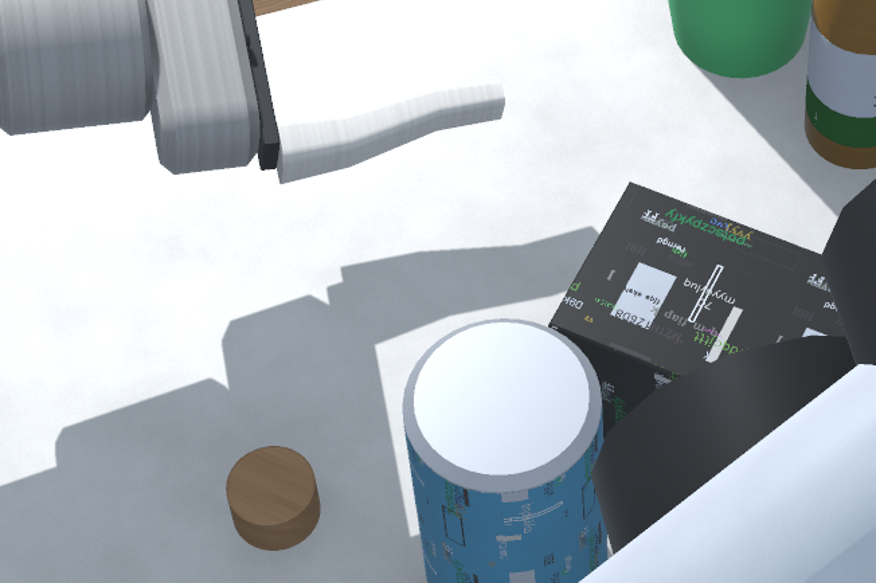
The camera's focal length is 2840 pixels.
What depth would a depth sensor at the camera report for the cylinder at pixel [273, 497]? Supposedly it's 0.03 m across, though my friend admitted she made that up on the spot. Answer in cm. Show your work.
Real size ≈ 3.2 cm
Edges: (230, 509), (316, 487)
Apparent size = √((316 − 230)² + (509 − 487)²) = 89 px
Depth = focal length × real size ÷ apparent size = 2840 × 3.2 ÷ 89 = 102.1 cm
